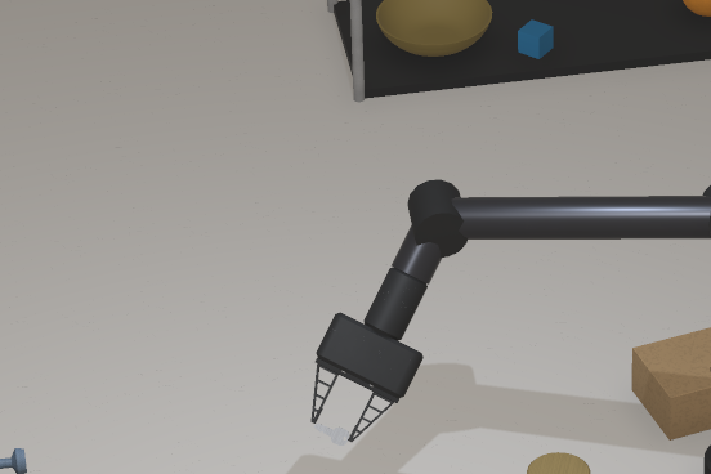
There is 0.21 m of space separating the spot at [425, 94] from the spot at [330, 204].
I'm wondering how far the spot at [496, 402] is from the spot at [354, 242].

0.28 m.

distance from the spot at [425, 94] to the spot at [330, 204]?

0.21 m.

